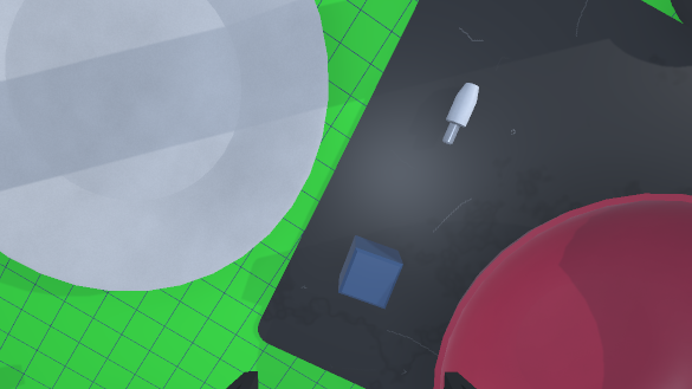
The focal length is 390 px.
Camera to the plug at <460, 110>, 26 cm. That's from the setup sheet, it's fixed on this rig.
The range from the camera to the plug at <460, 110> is 26 cm.
